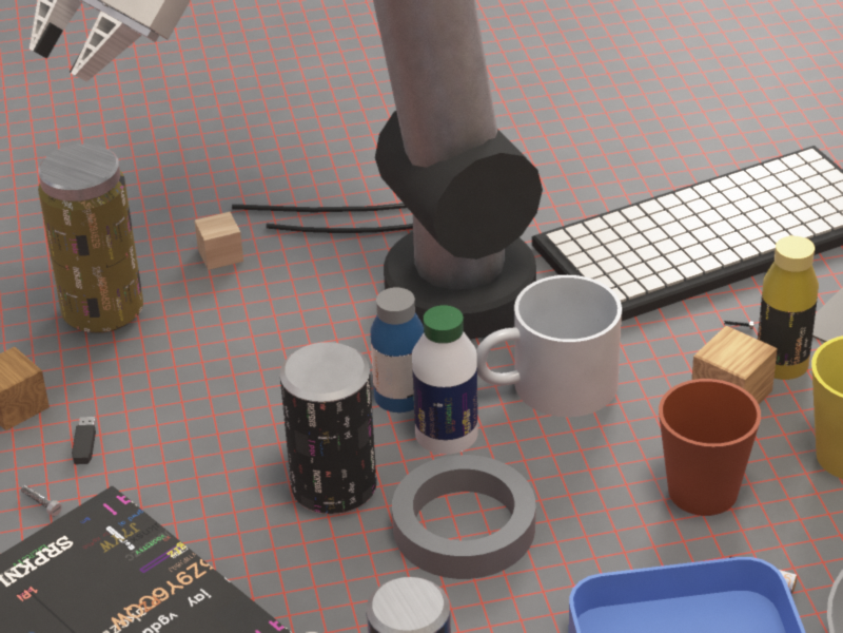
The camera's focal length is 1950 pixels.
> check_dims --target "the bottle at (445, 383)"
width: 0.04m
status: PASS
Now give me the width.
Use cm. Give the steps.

Real span = 4.0 cm (as stated)
So the width is 4.0 cm.
